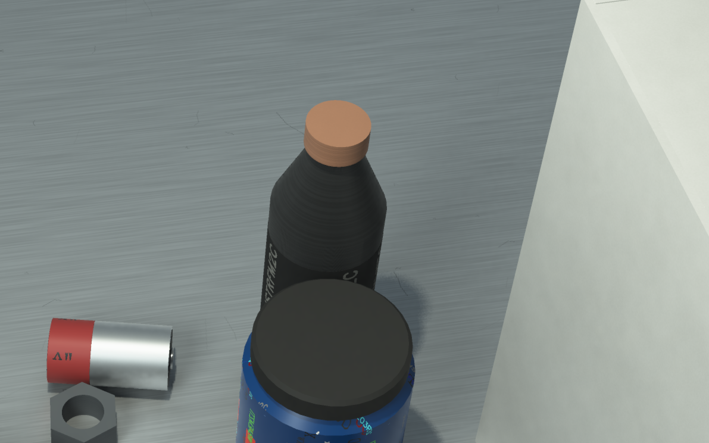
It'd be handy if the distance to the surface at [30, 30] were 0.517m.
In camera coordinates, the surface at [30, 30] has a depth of 1.159m.
